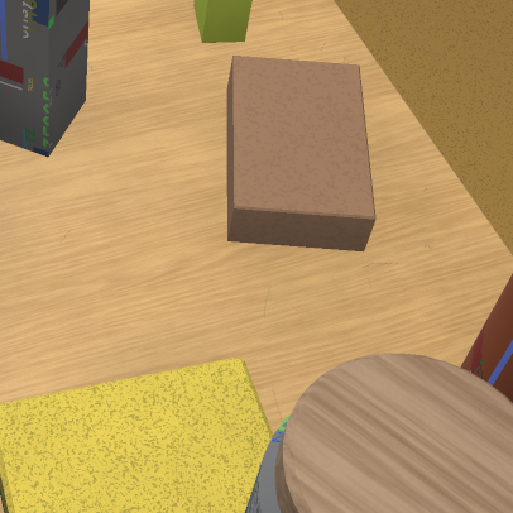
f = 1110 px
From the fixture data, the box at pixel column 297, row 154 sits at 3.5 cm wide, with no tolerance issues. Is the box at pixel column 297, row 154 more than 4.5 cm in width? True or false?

false

